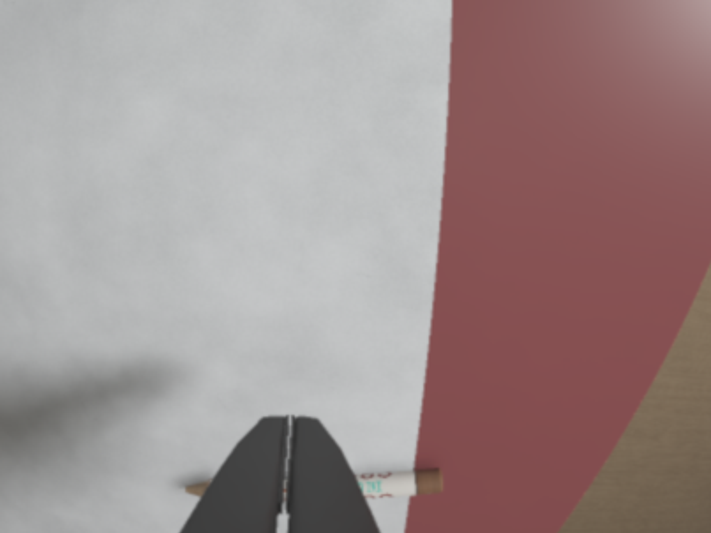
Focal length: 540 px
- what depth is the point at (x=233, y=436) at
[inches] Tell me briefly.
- About 8 inches.
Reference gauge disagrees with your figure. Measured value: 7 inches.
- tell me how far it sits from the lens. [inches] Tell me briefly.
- No need to estimate: it's 7 inches.
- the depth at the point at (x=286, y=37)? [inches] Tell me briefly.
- 4.8 inches.
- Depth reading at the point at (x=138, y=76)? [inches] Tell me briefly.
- 4.9 inches.
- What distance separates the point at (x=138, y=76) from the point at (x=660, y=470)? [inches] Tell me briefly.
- I get 66.7 inches.
